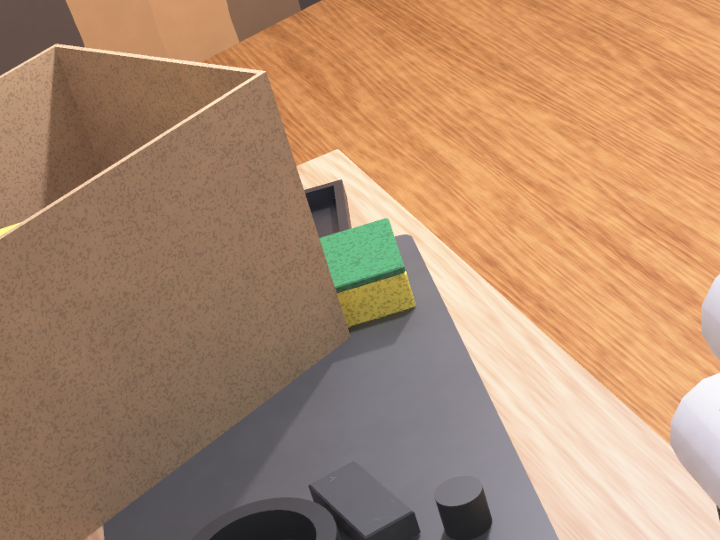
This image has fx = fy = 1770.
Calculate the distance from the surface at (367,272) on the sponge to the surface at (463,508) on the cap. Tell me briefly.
approx 305 mm
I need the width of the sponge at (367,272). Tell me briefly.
That'd be about 53 mm.
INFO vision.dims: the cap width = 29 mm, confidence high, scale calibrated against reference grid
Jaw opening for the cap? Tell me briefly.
I'll go with the given 29 mm.
